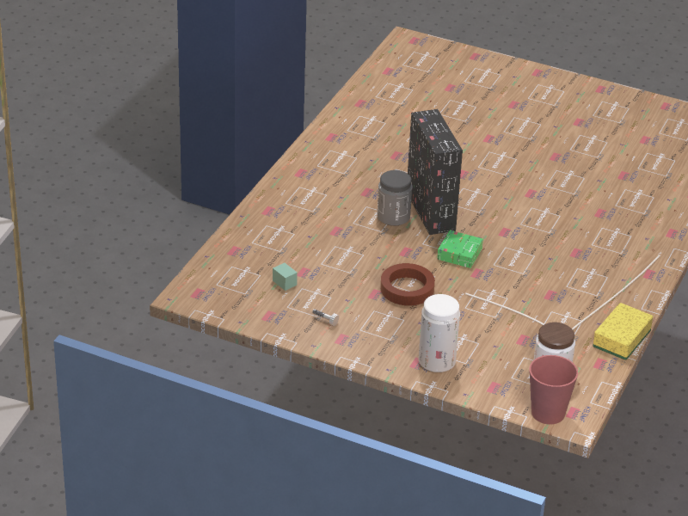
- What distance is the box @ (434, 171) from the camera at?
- Roughly 3.96 m
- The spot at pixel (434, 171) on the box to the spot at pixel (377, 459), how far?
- Roughly 0.84 m
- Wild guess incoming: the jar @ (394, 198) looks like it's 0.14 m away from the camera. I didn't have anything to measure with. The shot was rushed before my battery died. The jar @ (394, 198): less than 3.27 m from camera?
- No
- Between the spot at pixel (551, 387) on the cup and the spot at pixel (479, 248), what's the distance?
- Roughly 0.55 m
